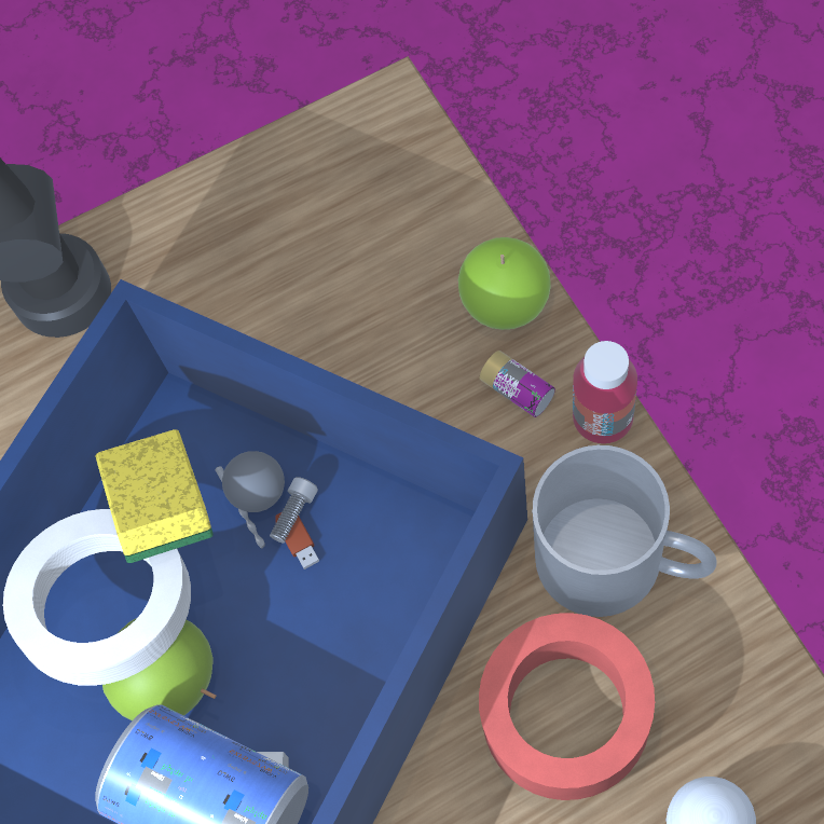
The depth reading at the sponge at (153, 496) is 0.951 meters.
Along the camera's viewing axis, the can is 0.899 meters out.
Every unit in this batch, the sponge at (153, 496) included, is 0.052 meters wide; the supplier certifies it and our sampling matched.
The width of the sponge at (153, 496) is 0.052 meters.
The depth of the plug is 1 meter.
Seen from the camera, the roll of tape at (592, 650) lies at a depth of 0.944 meters.
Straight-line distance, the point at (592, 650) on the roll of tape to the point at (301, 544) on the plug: 0.209 meters.
